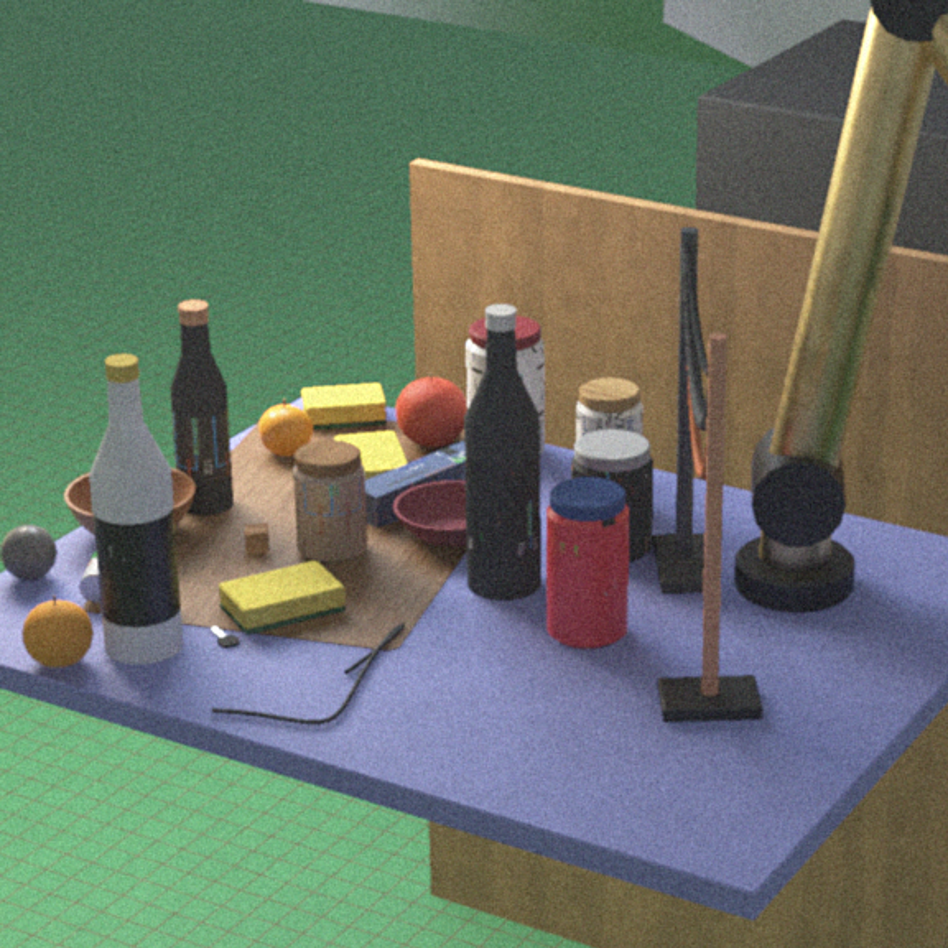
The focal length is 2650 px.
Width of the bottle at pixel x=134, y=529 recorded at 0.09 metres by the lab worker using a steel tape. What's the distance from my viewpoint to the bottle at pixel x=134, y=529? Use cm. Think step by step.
Physical span = 9.0 cm (as stated)
Edges: (92, 512), (171, 505)
Apparent span = √((171 − 92)² + (512 − 505)²) = 79 px
Distance = focal length × physical span / apparent span = 2650 × 9.0 / 79 = 301.9 cm
